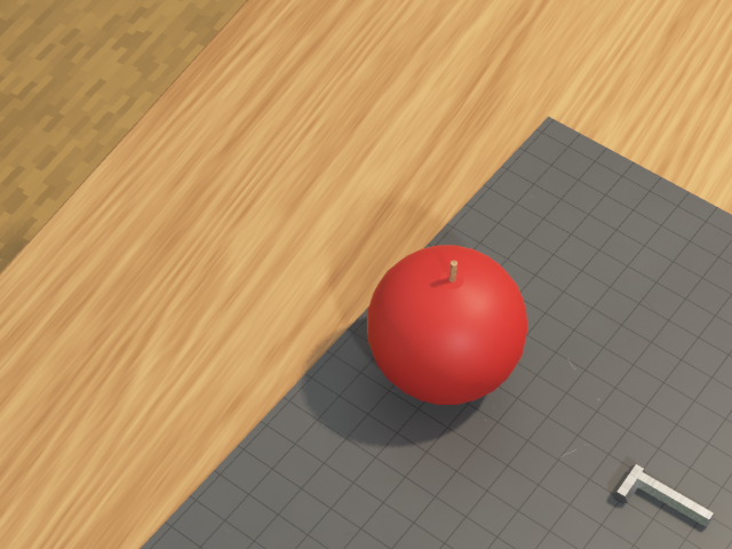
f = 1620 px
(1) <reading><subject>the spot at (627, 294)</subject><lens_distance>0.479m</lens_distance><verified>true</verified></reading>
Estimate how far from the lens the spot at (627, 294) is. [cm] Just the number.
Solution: 47.9
